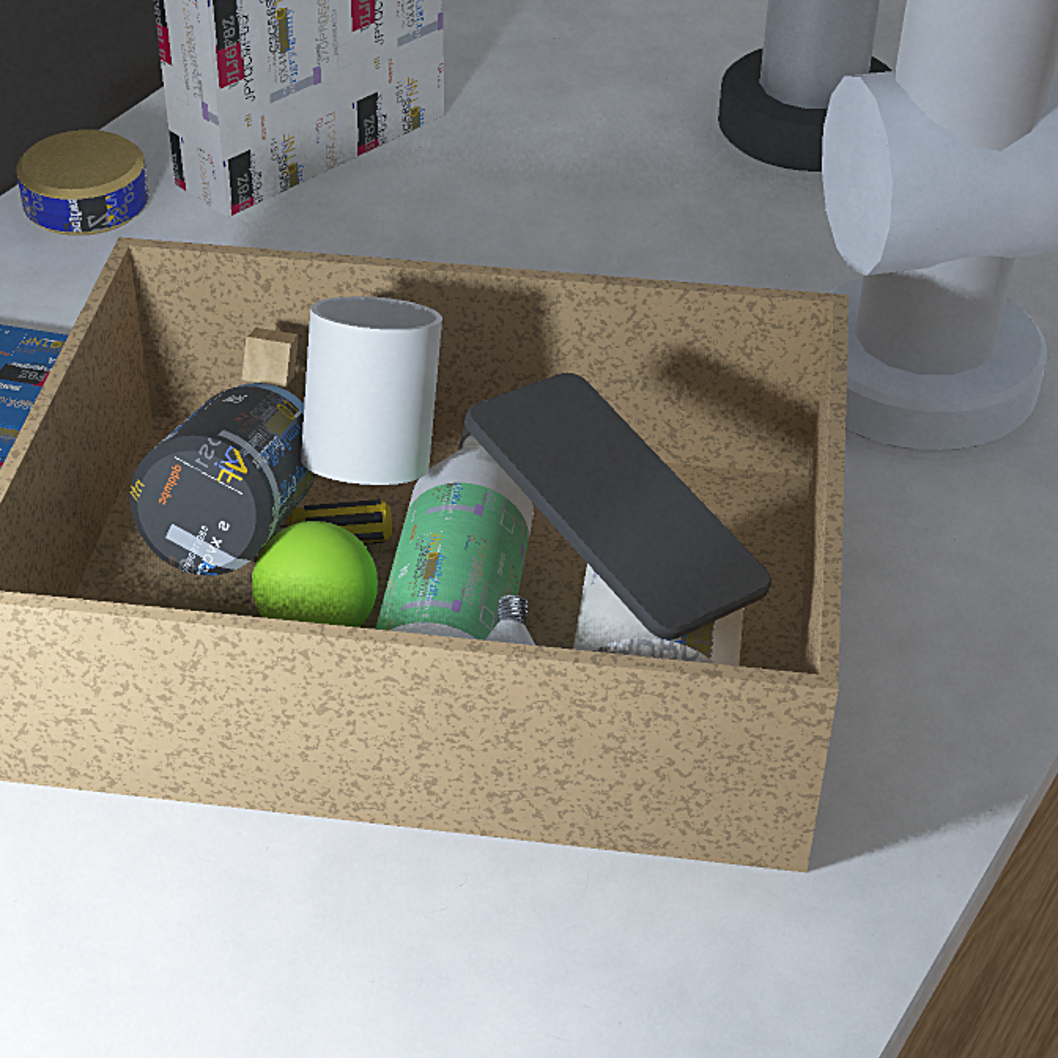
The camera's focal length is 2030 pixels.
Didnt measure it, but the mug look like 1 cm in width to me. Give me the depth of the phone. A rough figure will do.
roughly 98 cm
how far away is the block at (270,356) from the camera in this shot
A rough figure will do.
roughly 109 cm
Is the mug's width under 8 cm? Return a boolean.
true
